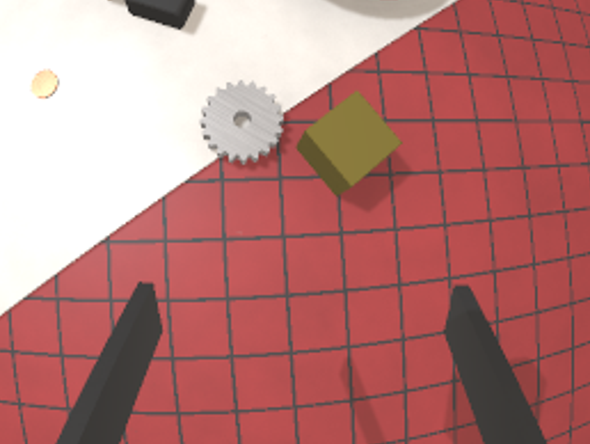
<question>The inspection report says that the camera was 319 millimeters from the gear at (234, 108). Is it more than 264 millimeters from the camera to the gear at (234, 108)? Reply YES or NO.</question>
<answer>YES</answer>
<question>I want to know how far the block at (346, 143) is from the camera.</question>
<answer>296 millimeters</answer>
